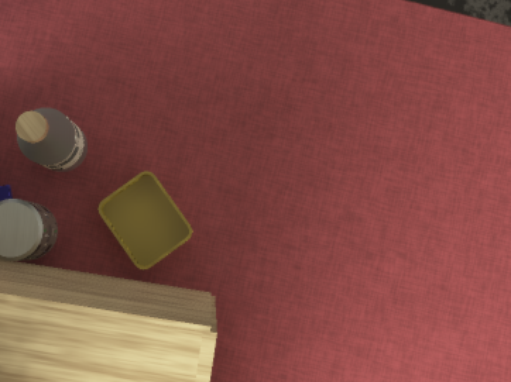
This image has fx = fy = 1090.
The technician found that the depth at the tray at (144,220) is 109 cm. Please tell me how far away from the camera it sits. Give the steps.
Distance from the camera = 109.0 cm (from the question)
There's nothing to calculate: the depth is 109.0 cm.
